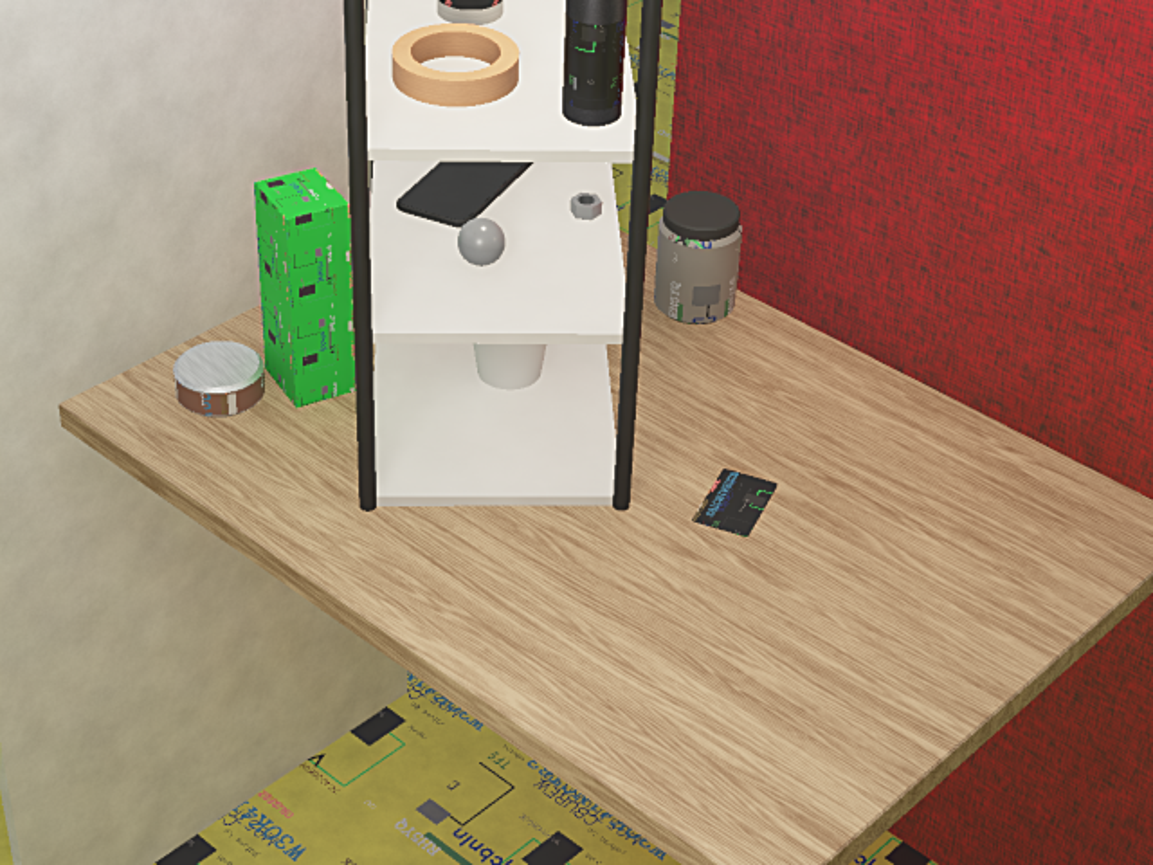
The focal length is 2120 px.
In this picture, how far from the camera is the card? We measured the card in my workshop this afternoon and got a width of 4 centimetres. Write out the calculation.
True size: about 4.0 cm (given)
Edges: (711, 488), (759, 516)
Apparent size = sqrt((759 - 711)^2 + (516 - 488)^2) = 56 px
Depth = focal length * true size / apparent size = 2120 * 4.0 / 56 = 151.4 cm
